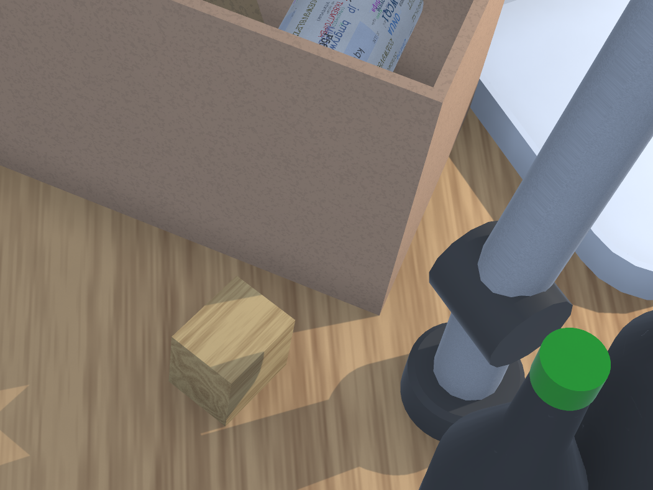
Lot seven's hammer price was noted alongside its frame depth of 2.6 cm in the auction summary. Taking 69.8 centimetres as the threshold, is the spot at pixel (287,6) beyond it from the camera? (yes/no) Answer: yes
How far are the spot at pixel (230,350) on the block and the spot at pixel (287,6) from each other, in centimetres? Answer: about 30 centimetres
